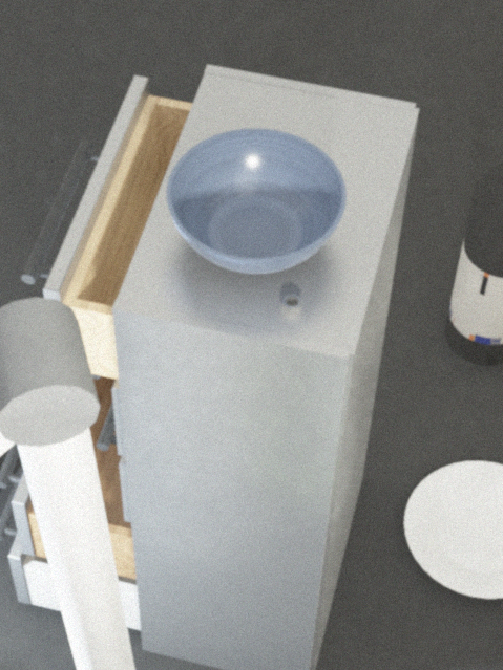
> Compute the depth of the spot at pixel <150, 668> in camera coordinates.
147.1 cm
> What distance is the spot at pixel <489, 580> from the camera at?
152.7 cm
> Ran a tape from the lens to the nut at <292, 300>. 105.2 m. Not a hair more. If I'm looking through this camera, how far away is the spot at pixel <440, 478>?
159.6 cm
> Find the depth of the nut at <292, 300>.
105.2 m can't be right. It looks like about 105.2 cm.
